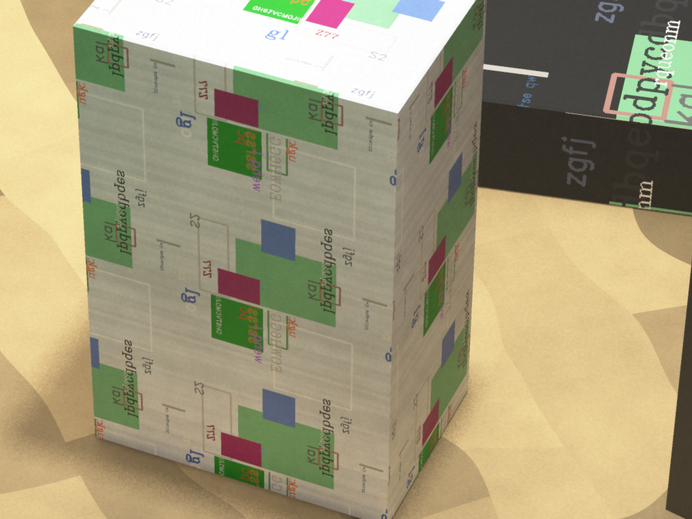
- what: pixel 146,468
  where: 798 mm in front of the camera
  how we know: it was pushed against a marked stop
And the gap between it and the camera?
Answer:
798 mm
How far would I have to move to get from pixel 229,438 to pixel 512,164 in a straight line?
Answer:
approx. 137 mm
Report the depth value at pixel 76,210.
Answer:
approx. 876 mm
